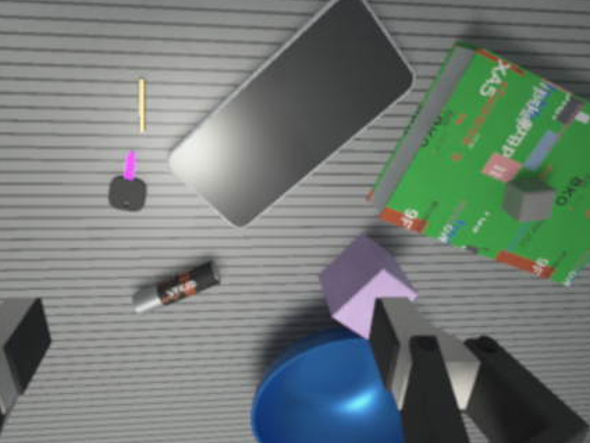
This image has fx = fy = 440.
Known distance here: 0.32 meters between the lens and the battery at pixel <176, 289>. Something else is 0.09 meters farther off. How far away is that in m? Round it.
0.41 meters.
